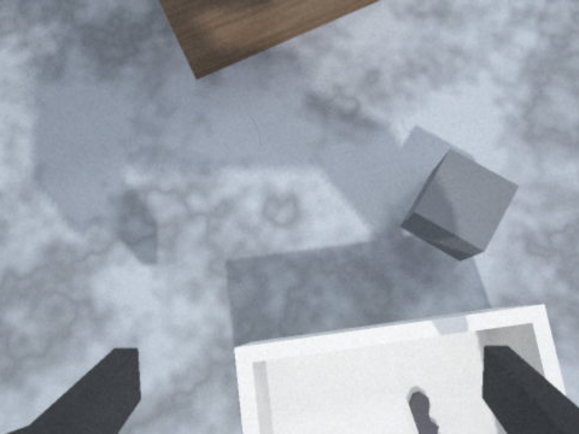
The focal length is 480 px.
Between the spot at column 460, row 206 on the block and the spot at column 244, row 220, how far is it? Around 3.6 in.
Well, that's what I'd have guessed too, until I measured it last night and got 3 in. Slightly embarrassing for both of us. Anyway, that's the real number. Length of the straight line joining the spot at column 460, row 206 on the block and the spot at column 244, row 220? No need to estimate: it's 3 in.
